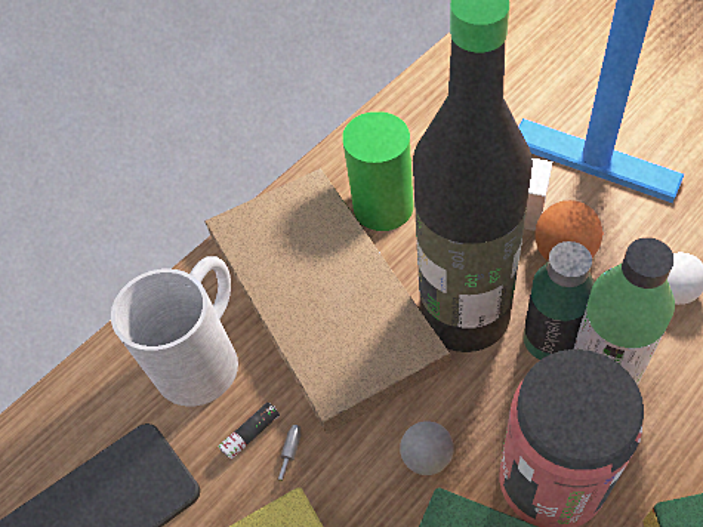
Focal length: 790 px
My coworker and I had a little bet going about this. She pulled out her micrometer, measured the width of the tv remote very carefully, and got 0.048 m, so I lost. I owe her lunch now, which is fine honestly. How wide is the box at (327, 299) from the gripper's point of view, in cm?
11.2 centimeters
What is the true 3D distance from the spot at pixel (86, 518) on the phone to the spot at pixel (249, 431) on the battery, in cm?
12.9 centimeters
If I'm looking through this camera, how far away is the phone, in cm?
57 centimeters
